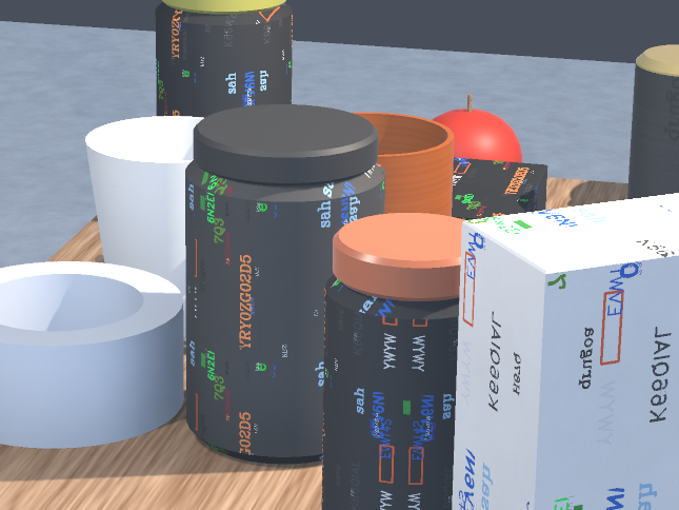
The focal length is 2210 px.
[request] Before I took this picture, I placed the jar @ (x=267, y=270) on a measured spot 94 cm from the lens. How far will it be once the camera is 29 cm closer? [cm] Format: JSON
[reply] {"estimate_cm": 65}
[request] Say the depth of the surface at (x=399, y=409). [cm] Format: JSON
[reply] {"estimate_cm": 79.5}
